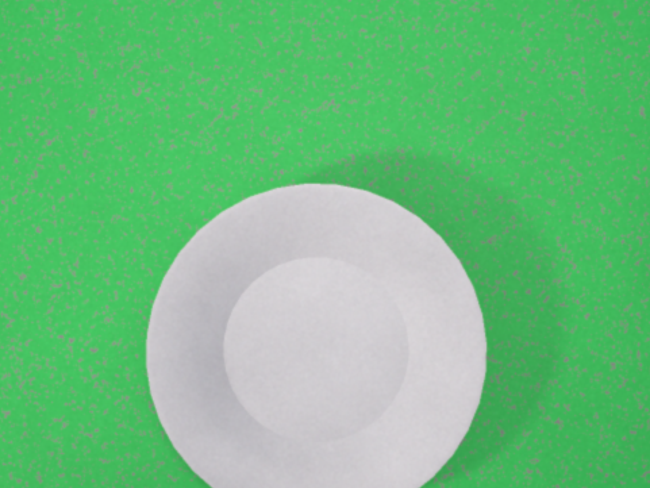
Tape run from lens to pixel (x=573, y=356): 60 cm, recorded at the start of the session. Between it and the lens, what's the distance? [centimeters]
From what you told me, 60 cm.
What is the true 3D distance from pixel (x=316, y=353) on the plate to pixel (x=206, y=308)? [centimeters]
It comes to 8.8 cm.
